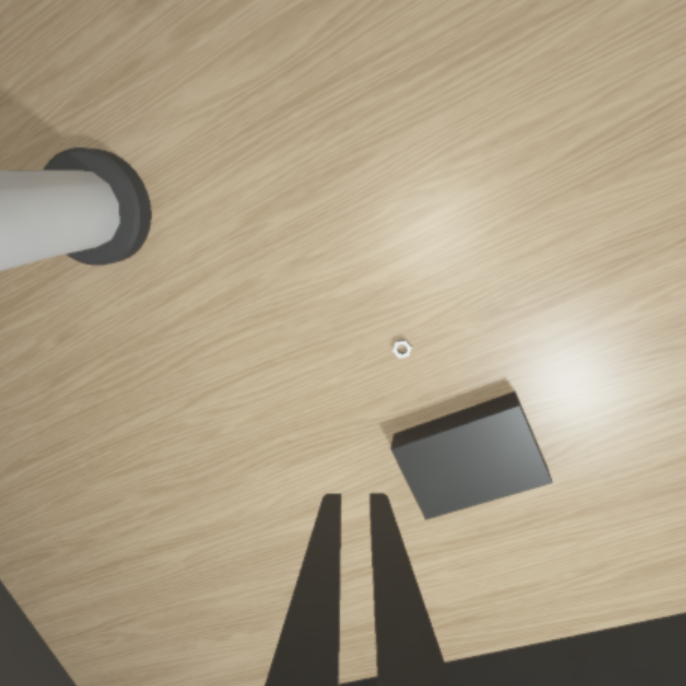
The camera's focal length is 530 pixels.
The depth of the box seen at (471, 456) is 41 cm.
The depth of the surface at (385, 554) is 13 cm.
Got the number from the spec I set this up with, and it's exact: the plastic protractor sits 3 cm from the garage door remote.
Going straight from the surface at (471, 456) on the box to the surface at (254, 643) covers 33 cm.
